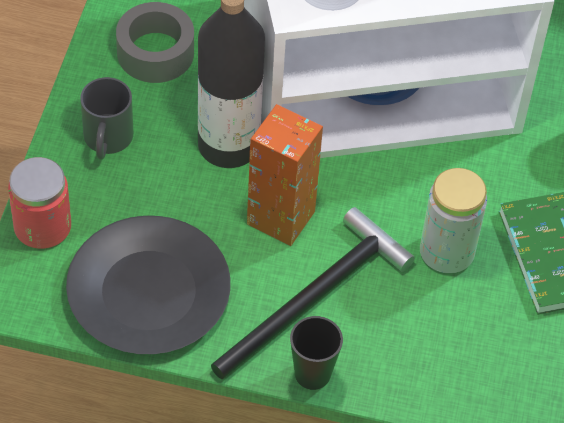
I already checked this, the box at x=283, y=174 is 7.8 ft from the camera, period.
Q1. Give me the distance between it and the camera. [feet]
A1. Based on your figure, 7.8 ft.

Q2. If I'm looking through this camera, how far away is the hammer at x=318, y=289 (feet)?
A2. 8 ft.

